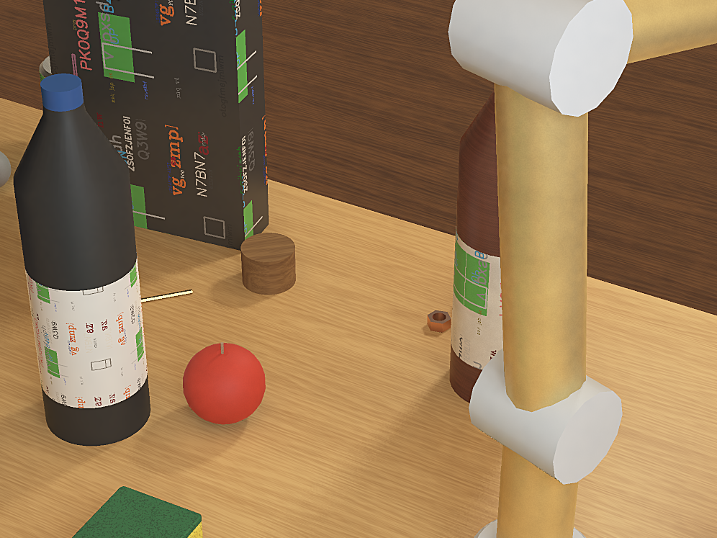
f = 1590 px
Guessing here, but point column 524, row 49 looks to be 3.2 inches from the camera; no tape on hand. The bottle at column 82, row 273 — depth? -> 47.8 inches
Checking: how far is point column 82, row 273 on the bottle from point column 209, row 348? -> 5.9 inches
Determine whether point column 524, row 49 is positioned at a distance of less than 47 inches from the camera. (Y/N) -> Y
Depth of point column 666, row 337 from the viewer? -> 56.6 inches
